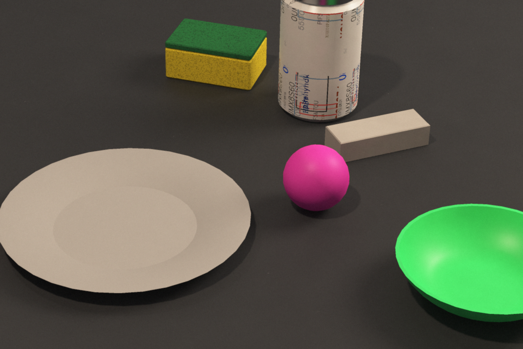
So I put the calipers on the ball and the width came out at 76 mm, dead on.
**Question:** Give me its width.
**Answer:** 76 mm

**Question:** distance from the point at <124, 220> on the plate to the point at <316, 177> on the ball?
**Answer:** 227 mm

